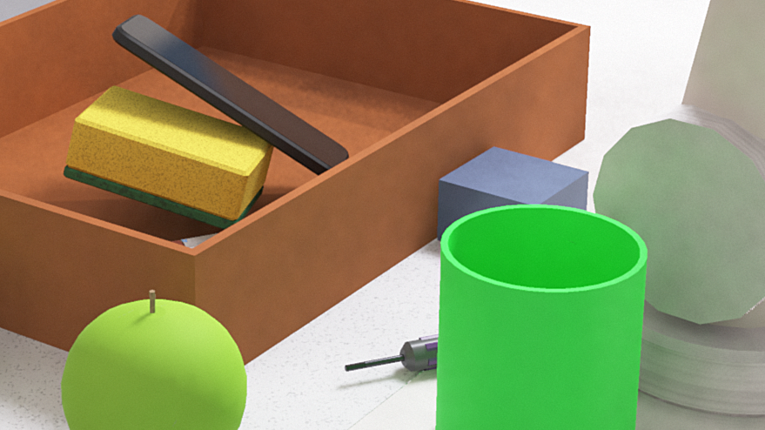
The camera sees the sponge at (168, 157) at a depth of 113 centimetres.
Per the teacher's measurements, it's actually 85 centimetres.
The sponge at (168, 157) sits 85 centimetres from the camera.
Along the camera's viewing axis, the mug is 67 centimetres out.
